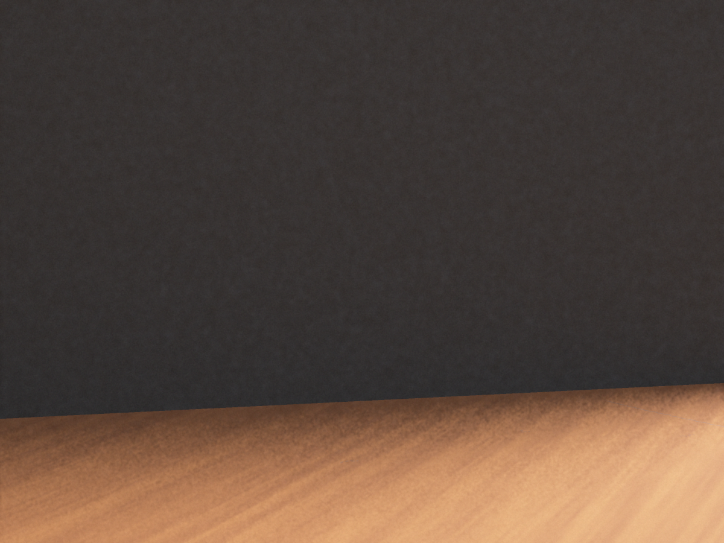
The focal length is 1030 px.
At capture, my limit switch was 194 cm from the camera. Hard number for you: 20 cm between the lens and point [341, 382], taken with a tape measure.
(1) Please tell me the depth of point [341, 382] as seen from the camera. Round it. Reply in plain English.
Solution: Point [341, 382] sits 20 cm from the camera.
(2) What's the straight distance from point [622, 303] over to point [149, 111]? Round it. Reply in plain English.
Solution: Going straight from point [622, 303] to point [149, 111] covers 10 cm.
